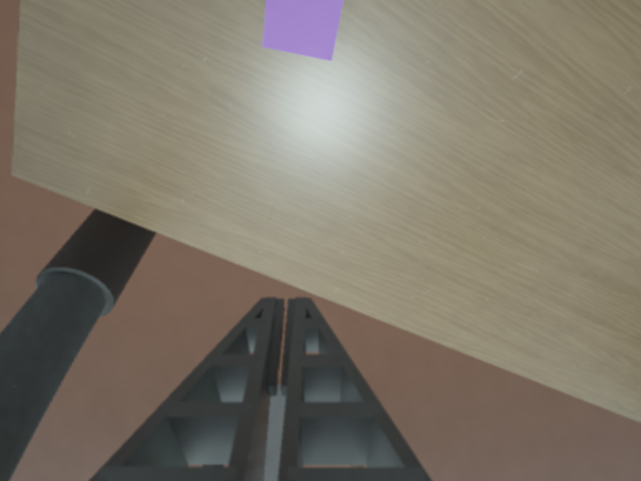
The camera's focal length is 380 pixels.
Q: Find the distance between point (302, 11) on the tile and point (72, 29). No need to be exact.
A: about 0.18 m
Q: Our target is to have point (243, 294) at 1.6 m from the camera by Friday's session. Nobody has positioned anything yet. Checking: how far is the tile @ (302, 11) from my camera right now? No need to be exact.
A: about 0.28 m
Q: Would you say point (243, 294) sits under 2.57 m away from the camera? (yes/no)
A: yes
